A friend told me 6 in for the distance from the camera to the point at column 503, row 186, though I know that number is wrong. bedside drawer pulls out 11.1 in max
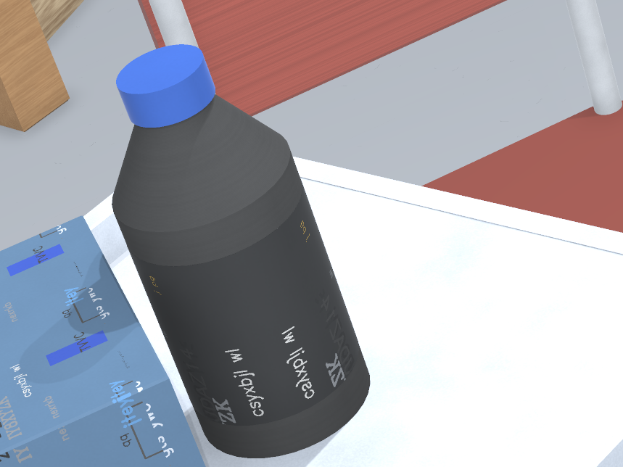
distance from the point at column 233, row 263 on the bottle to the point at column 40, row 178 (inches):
108.5
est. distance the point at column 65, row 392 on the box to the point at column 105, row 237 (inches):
11.2
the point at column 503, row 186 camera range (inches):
85.8
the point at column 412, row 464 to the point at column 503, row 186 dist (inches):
56.6
